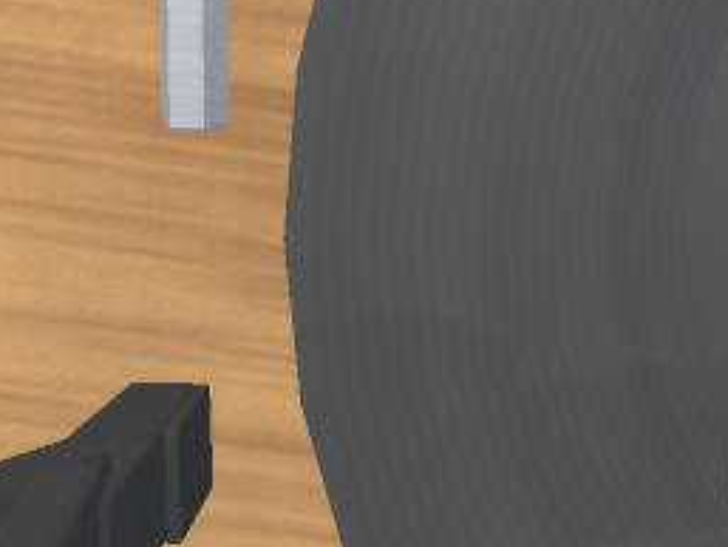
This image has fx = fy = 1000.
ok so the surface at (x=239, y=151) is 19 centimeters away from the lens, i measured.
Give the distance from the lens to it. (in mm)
190 mm.
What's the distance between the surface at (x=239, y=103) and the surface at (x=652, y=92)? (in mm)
76 mm.
